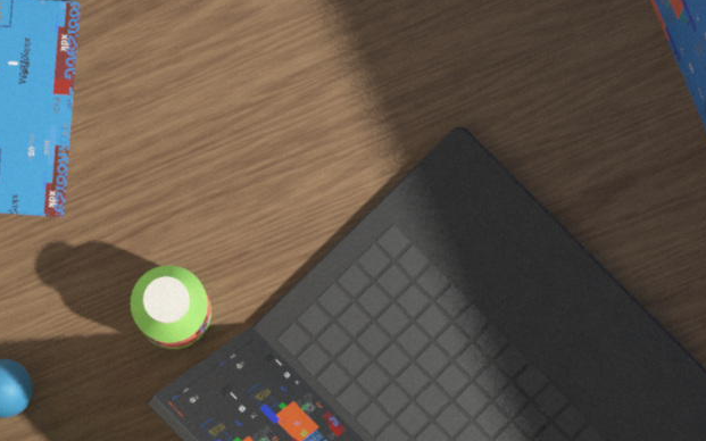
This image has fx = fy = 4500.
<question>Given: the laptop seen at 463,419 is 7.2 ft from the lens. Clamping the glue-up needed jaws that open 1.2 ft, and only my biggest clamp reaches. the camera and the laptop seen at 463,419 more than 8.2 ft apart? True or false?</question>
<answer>false</answer>
